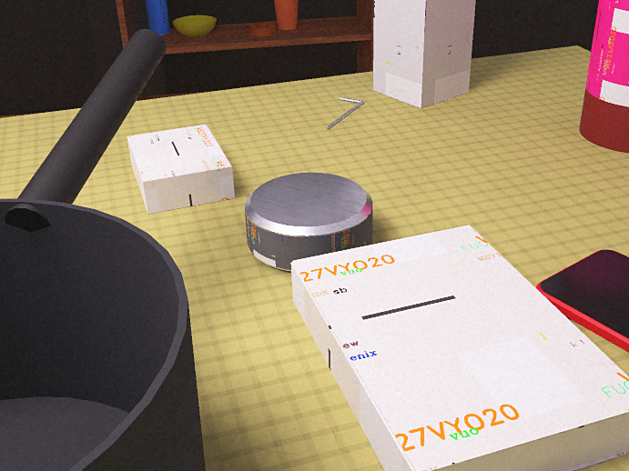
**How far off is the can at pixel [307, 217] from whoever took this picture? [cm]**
approx. 47.9 centimeters

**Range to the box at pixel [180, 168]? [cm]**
approx. 56.3 centimeters

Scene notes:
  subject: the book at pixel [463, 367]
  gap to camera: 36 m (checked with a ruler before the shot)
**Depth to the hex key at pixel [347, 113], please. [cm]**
approx. 71.7 centimeters

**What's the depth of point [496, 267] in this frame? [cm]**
approx. 43.5 centimeters

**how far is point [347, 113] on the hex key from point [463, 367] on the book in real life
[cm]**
approx. 40 centimeters

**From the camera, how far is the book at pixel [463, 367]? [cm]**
About 36.2 centimeters, going by the photo. Is 36 m a typo?

